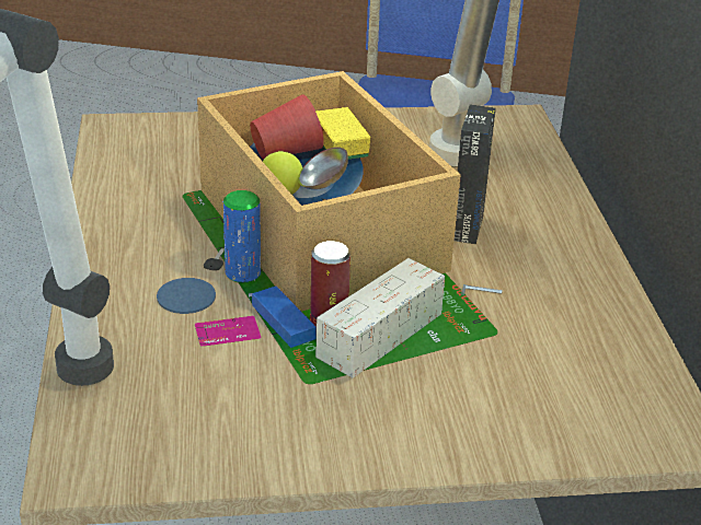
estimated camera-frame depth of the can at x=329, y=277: 1.59 m.
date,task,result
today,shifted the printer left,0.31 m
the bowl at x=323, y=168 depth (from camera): 1.81 m.
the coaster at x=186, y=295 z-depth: 1.72 m.
